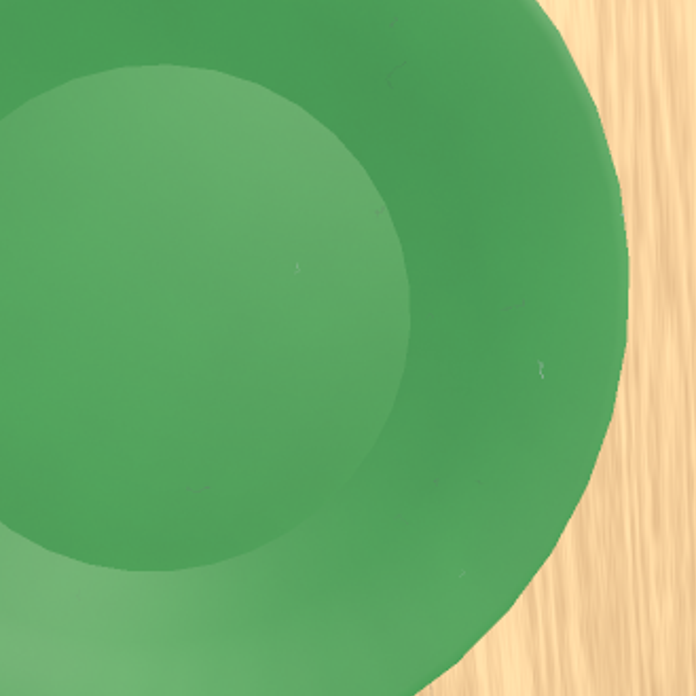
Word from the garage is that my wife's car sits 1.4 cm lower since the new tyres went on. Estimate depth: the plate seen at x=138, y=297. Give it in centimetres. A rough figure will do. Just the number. 21
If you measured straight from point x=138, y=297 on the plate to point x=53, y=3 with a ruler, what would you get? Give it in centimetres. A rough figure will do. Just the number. 6
